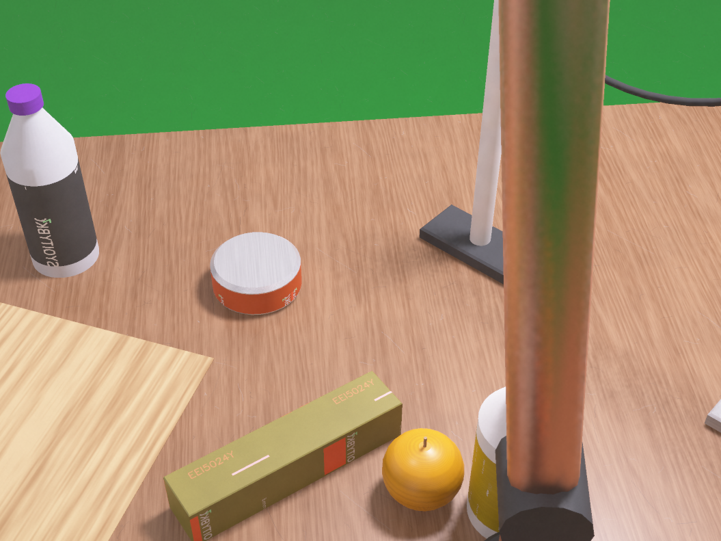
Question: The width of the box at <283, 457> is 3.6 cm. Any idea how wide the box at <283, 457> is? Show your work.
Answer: True size ≈ 3.6 cm (given)
Answer: 3.6 cm
